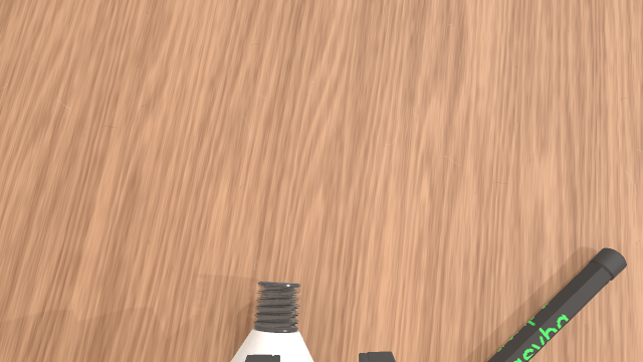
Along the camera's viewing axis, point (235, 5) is 210 mm out.
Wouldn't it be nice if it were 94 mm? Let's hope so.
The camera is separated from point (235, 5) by 210 mm.
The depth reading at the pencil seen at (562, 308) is 177 mm.
